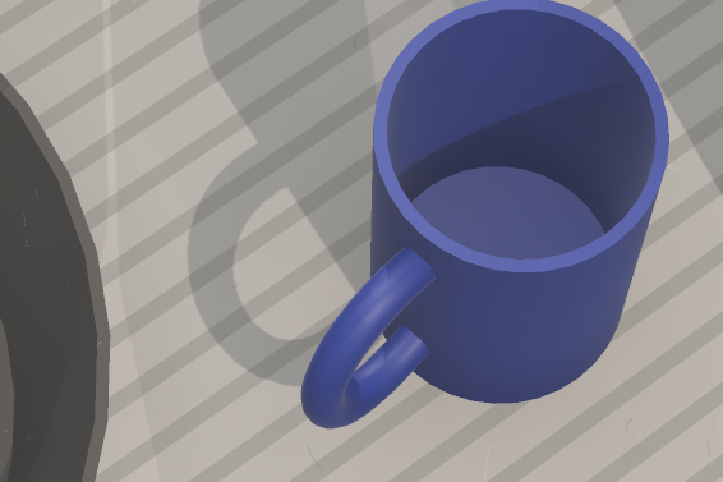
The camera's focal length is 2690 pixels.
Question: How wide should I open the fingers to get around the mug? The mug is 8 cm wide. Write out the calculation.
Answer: True size = 8.0 cm (from the question)
There's nothing to calculate: the width is 8.0 cm.
